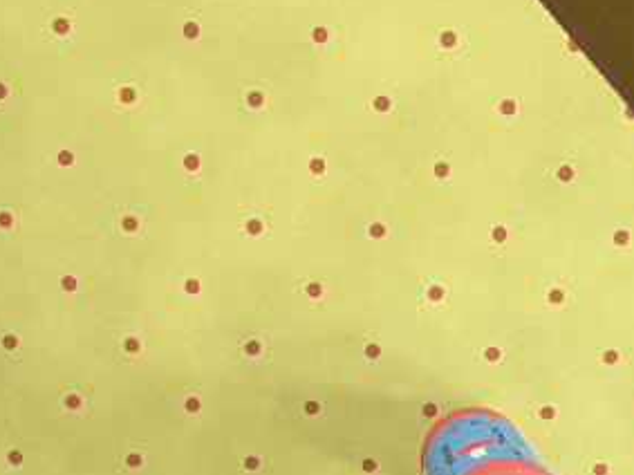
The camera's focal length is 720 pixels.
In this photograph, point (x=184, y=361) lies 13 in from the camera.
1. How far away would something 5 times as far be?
65 in
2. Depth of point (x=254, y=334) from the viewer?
12.9 in
